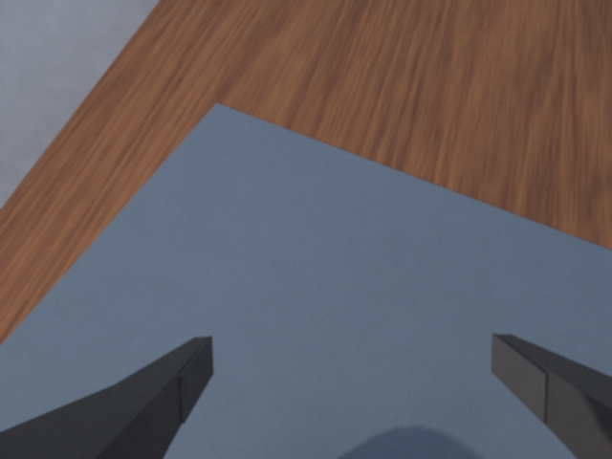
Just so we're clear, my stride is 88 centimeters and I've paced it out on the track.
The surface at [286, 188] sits 24.6 centimeters from the camera.
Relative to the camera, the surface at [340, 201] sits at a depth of 23.4 centimeters.
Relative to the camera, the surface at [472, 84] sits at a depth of 25.9 centimeters.
